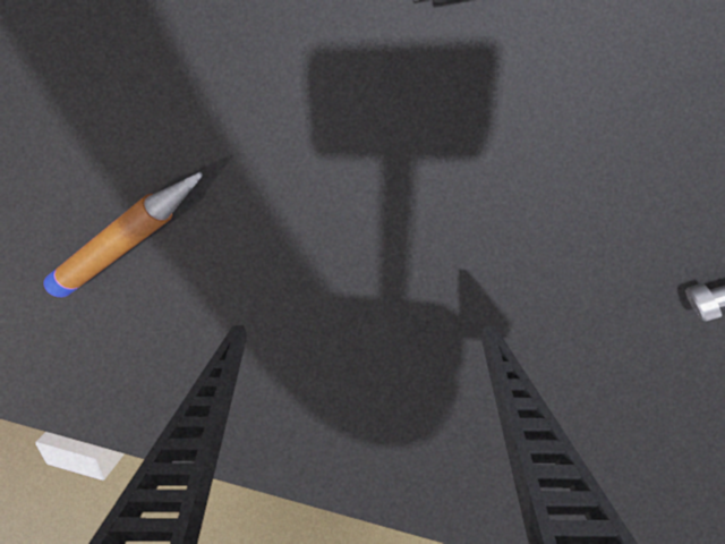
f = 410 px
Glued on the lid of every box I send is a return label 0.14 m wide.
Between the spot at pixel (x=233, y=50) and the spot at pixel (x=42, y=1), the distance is 0.086 m.
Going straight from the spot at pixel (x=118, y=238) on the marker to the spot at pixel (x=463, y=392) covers 0.207 m.
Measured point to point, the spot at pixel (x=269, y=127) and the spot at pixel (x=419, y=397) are 0.173 m apart.
